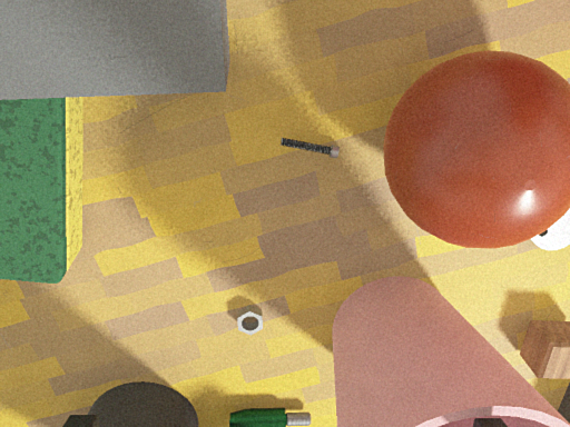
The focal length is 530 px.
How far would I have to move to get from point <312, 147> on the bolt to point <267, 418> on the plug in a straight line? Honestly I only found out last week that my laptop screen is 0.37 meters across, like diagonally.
0.12 meters

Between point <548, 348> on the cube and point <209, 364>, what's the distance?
0.14 meters

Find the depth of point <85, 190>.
0.19 meters

